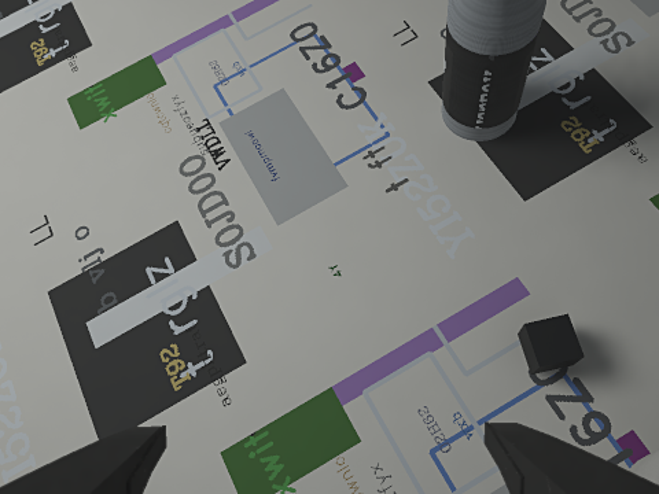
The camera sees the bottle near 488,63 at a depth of 30.7 centimetres.
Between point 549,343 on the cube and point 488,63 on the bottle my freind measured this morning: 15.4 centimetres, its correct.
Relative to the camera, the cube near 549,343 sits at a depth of 29.9 centimetres.
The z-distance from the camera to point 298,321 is 34.8 centimetres.
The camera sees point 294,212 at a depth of 37.7 centimetres.
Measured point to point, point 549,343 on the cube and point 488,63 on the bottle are 15.4 centimetres apart.
